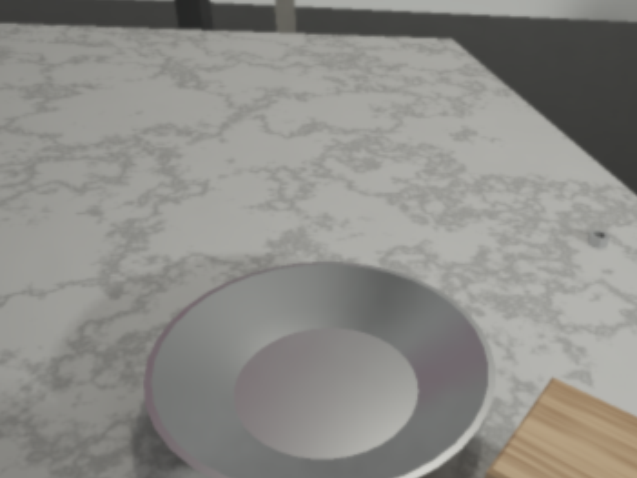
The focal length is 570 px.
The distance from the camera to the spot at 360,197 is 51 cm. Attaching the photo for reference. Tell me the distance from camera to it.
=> 51 cm
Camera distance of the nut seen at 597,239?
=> Roughly 43 cm
